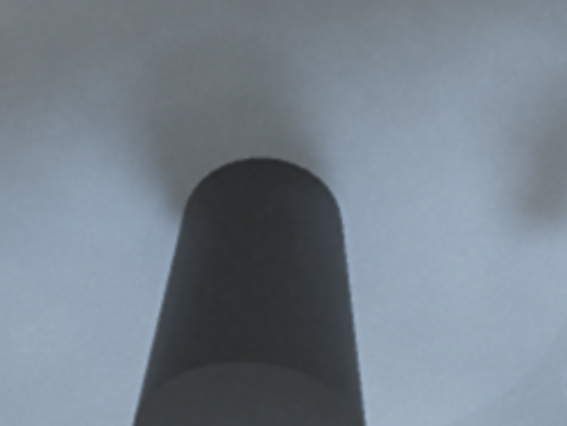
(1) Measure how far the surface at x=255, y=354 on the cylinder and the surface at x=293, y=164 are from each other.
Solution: About 4.6 cm
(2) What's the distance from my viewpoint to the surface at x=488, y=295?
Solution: About 13.7 cm
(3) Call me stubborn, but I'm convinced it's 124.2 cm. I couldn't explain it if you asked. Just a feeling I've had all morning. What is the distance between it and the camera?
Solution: About 13.7 cm
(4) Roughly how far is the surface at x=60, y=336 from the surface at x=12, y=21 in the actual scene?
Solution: About 7 cm
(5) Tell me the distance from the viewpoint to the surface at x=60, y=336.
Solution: About 13.6 cm
